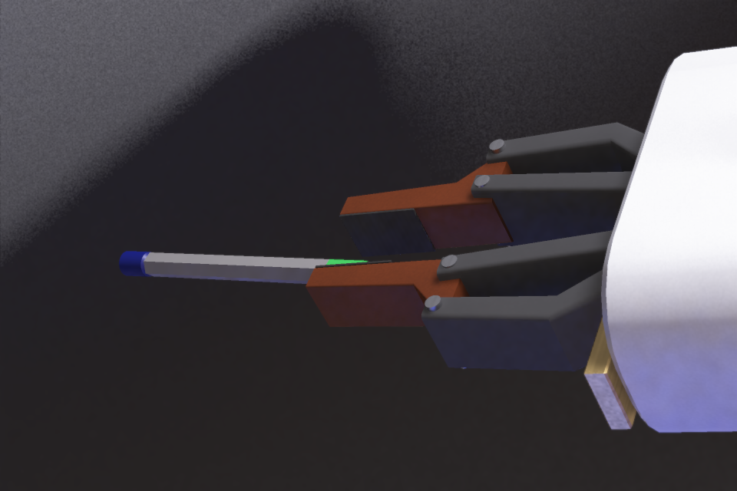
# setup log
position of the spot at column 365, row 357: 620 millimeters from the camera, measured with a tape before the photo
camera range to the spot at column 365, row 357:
620 millimeters
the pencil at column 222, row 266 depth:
429 millimeters
